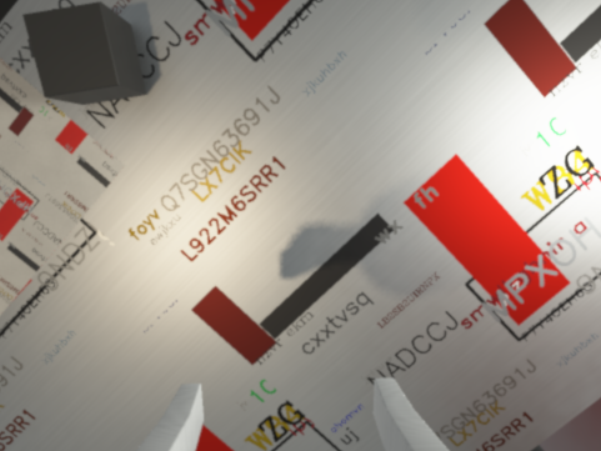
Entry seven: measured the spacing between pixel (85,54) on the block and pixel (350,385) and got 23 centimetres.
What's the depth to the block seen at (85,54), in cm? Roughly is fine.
The camera is 18 centimetres from the block seen at (85,54).
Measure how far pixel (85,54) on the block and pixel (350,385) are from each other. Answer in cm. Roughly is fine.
You said it's 23 centimetres.
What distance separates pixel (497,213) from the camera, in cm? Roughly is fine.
That's 23 centimetres.
